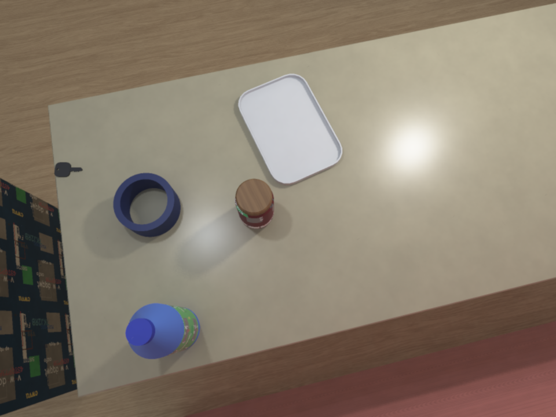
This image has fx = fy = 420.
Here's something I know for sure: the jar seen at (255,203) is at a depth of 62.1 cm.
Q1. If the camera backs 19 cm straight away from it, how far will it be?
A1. 81.1 cm

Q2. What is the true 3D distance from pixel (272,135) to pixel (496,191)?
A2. 40.7 cm

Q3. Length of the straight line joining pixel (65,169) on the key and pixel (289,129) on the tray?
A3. 40.3 cm

